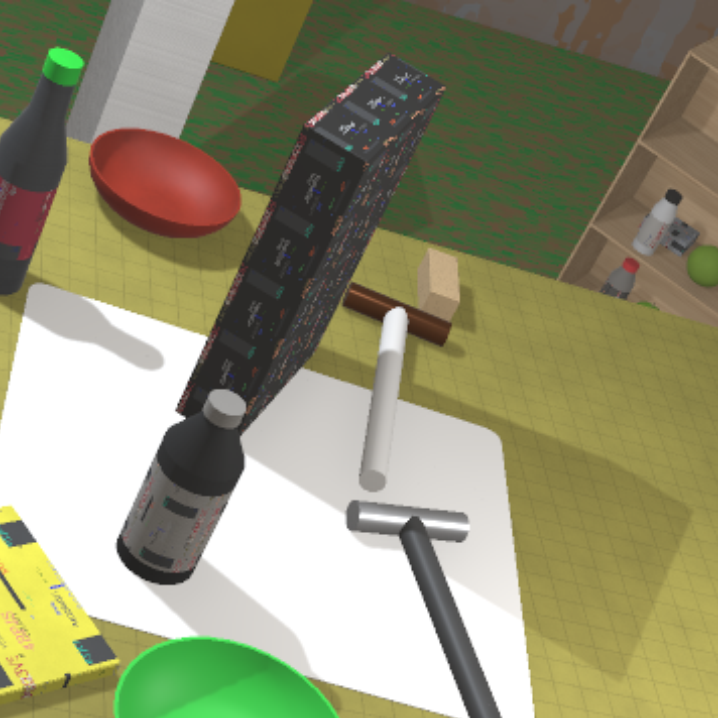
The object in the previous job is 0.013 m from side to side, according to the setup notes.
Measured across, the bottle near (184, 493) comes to 0.06 m.
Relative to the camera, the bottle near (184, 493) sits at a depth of 1.43 m.
